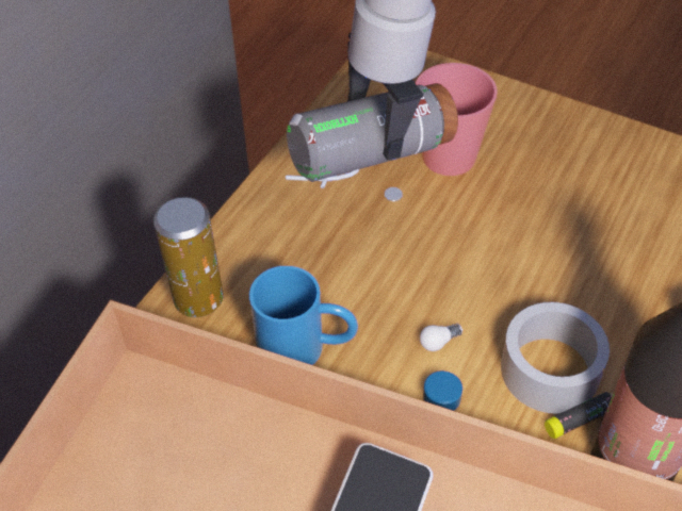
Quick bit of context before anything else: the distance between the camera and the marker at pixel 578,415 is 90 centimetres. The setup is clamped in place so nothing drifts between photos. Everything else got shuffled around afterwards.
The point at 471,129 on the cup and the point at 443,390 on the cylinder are 30.3 centimetres apart.
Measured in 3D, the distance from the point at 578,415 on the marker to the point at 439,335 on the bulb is 15.1 centimetres.
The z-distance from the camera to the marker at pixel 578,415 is 90 centimetres.
